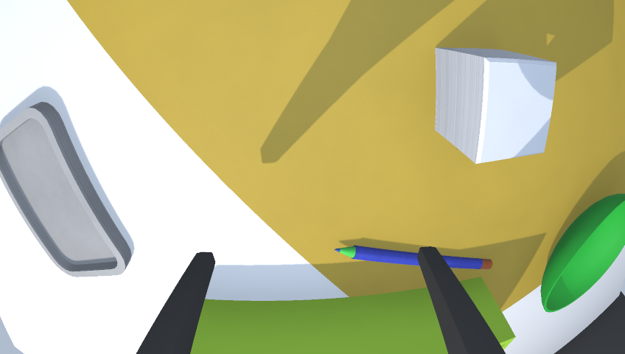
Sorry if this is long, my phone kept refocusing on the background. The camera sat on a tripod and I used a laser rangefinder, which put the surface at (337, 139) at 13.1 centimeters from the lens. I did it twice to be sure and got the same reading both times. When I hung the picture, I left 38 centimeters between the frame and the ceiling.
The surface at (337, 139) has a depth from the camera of 13.1 centimeters.
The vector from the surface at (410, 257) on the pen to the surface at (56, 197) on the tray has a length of 23.8 centimeters.
